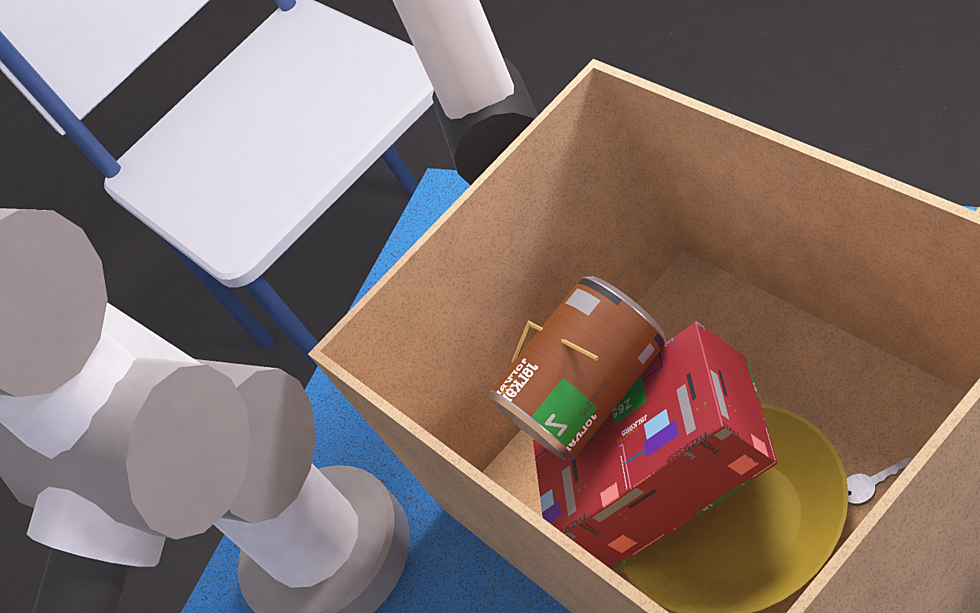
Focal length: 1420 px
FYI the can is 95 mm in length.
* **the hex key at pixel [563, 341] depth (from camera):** 791 mm
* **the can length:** 95 mm
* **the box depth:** 777 mm
